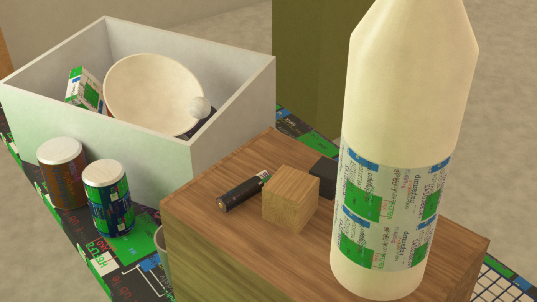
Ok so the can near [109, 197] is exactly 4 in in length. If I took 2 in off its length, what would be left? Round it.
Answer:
2 in.
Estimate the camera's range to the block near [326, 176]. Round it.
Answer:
18 in.
